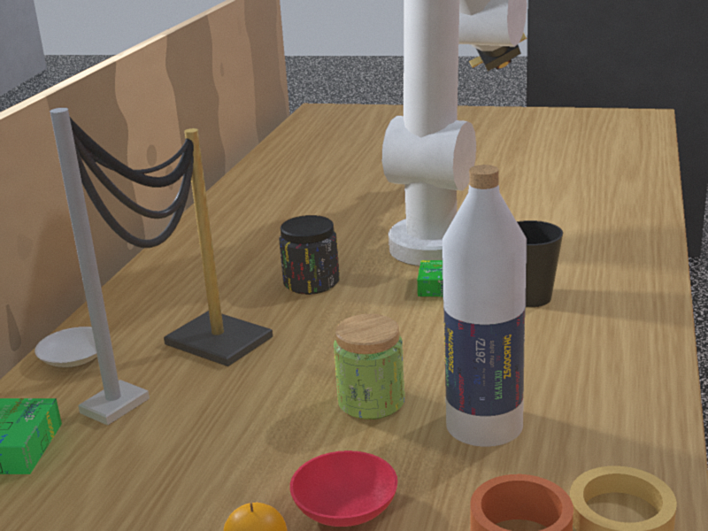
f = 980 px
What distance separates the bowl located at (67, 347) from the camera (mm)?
1350 millimeters
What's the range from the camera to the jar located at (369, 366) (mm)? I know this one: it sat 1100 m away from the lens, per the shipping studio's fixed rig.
I think there's been a mix-up: it looks like 1117 millimeters, not 1100 m.
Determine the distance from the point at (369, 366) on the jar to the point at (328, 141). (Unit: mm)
1098 millimeters
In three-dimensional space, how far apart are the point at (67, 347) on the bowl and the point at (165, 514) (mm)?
413 millimeters
